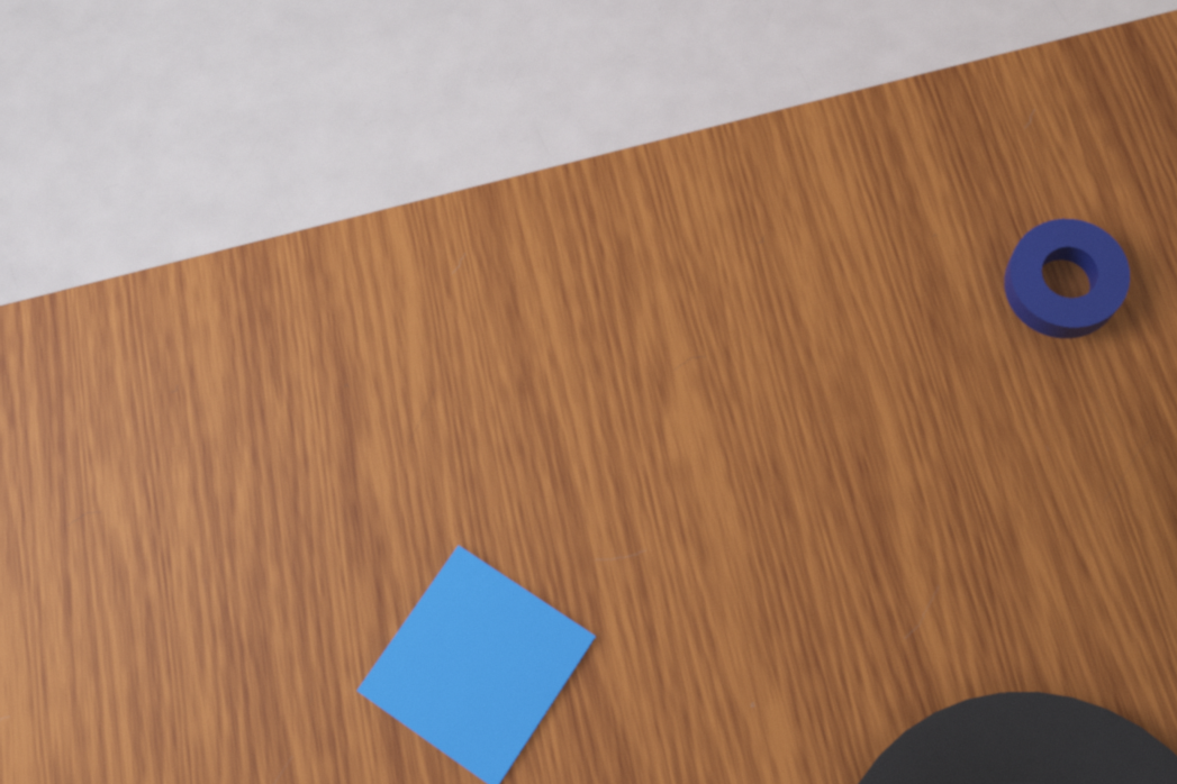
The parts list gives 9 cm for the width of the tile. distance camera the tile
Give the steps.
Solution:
Physical span ~ 9.0 cm (from the question)
Opposite edges: (406, 620), (546, 713)
Span in pixels = sqrt((546 - 406)**2 + (713 - 620)**2) = 168 px
Focal length ~ 1150 px
Depth = focal length * physical span / span in pixels = 1150 * 9.0 / 168 = 61.6 cm
